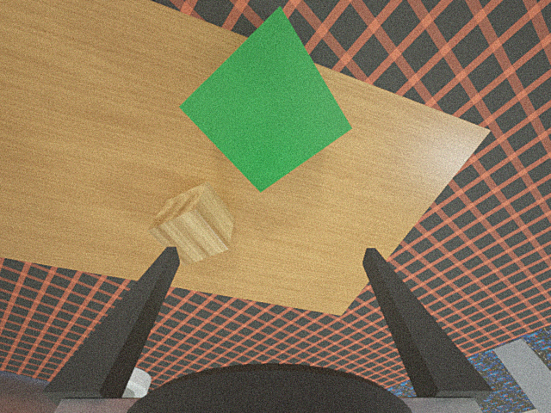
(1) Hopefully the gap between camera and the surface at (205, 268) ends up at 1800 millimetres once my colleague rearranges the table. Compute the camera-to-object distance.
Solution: The range from the camera to the surface at (205, 268) is 250 millimetres.
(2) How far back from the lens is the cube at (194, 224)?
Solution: The distance from the camera to the cube at (194, 224) is 166 millimetres.
